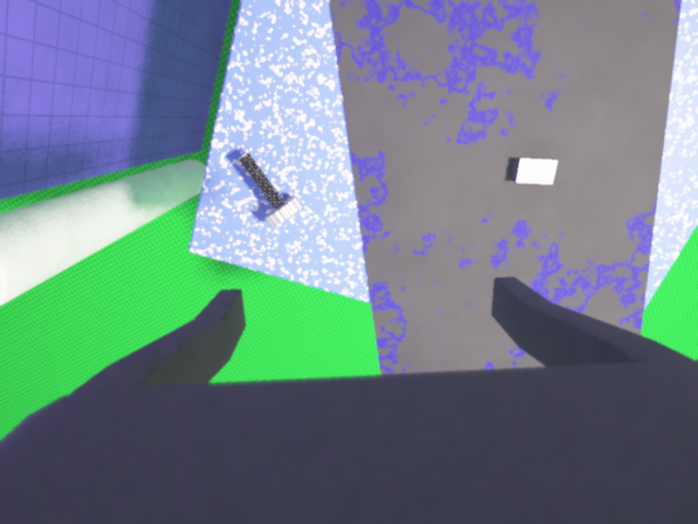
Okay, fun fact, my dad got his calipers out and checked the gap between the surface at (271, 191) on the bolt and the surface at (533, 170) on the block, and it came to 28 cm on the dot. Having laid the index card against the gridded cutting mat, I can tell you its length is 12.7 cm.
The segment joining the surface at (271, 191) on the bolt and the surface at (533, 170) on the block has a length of 28 cm.
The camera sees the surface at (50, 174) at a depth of 52.7 cm.
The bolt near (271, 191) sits 41.2 cm from the camera.
